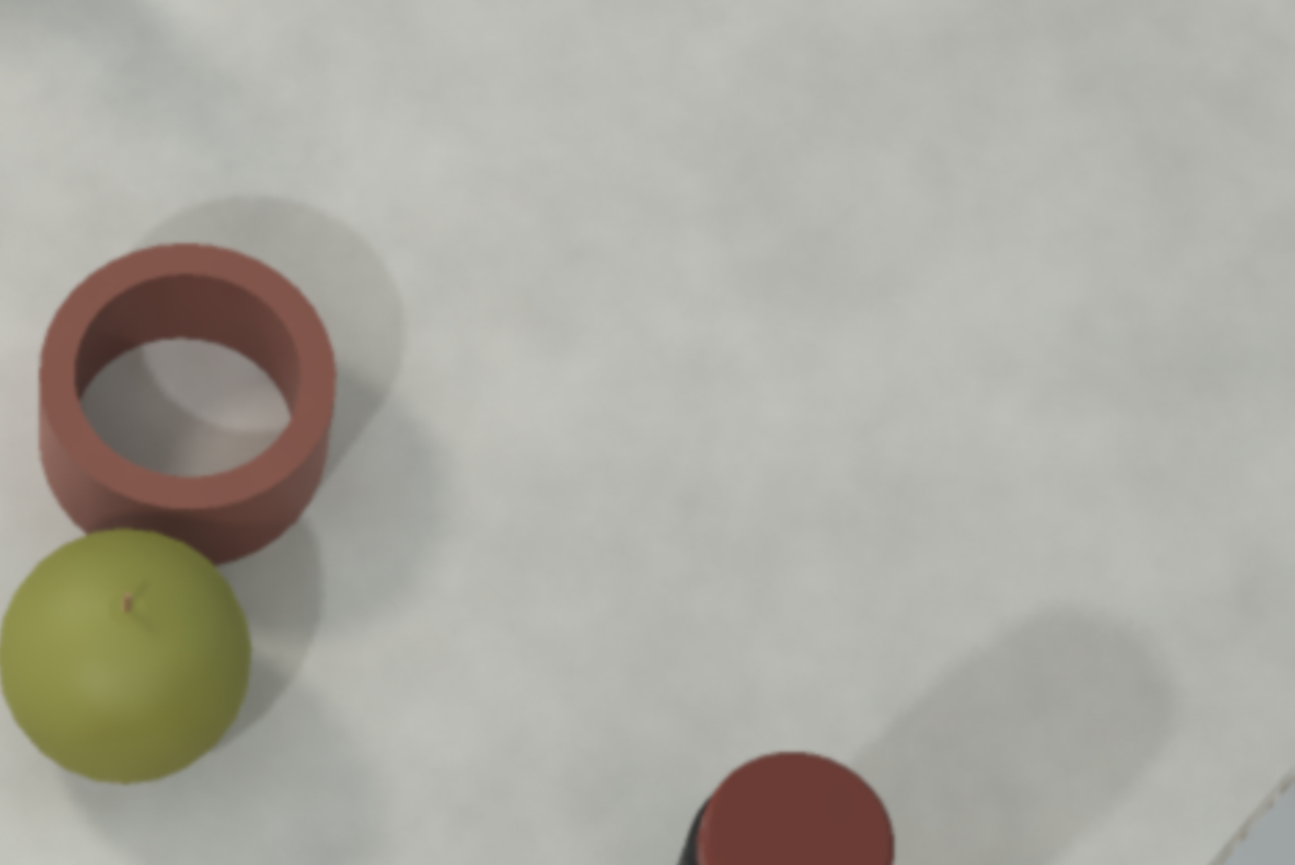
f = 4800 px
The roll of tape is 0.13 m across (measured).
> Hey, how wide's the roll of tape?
0.13 m.
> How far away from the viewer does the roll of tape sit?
2.17 m.
